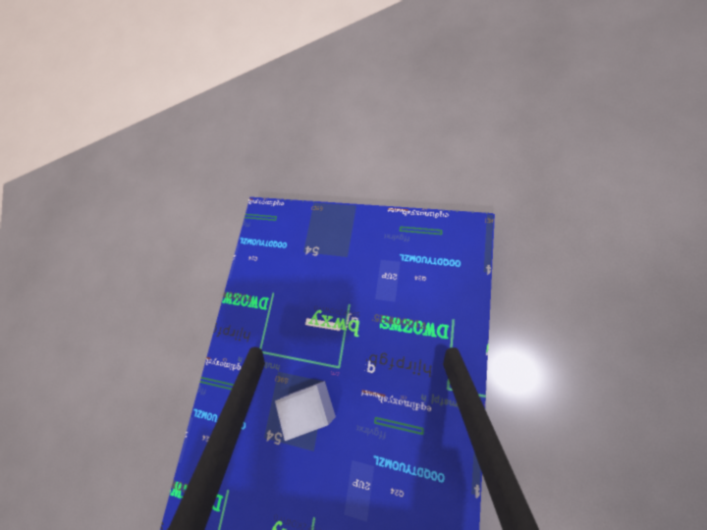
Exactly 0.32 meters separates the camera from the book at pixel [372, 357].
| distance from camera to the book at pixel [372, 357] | 0.32 meters |
